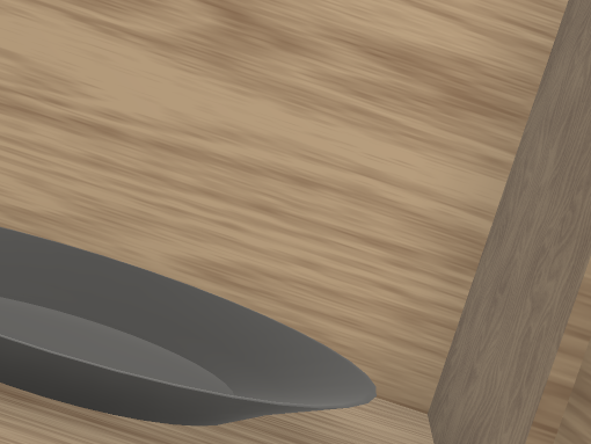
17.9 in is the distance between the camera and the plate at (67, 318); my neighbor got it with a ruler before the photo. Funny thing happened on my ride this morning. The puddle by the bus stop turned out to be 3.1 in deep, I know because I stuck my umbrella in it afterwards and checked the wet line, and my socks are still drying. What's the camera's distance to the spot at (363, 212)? 19.6 in
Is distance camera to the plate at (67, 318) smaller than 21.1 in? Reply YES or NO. YES
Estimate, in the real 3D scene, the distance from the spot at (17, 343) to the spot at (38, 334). 3.3 in
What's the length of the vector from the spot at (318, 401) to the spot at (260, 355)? 2.1 in
